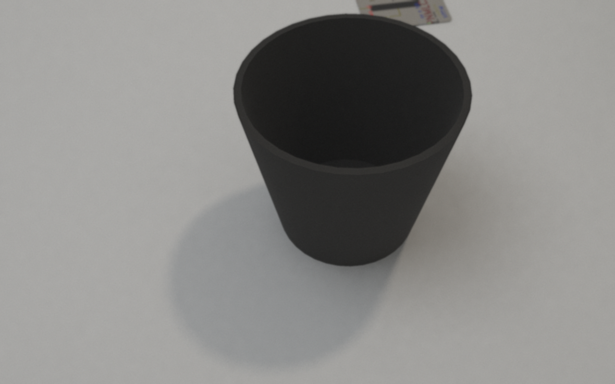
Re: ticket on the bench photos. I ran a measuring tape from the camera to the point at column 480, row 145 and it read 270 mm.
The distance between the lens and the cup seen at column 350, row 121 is 250 mm.
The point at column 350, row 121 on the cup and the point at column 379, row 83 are 21 mm apart.
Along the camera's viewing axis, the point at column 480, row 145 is 270 mm out.
